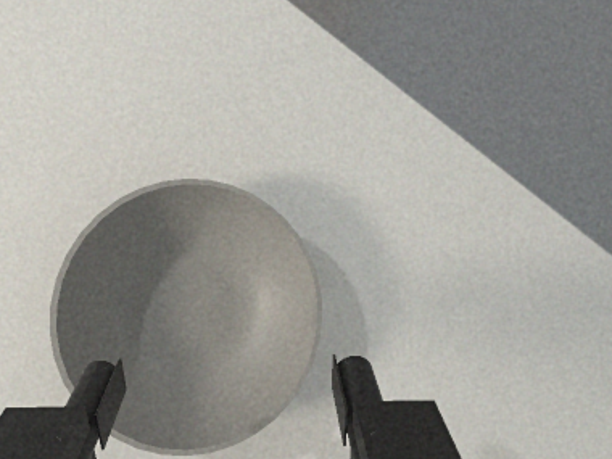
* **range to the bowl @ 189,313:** 28 centimeters
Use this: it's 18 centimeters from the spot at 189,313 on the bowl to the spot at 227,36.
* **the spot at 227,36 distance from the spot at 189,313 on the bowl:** 18 centimeters
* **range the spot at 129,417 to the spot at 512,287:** 29 centimeters
